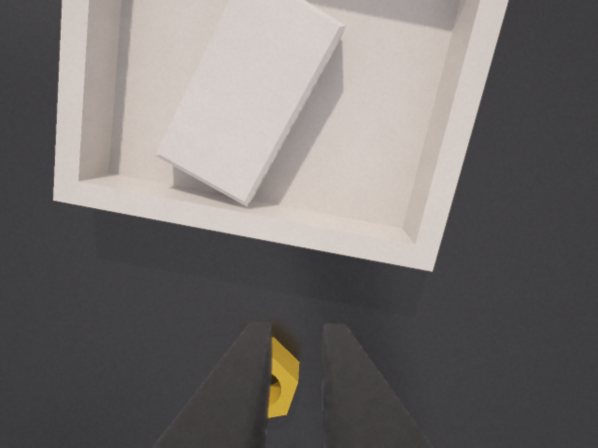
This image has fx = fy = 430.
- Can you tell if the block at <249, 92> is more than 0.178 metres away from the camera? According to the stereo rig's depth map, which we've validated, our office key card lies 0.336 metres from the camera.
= no
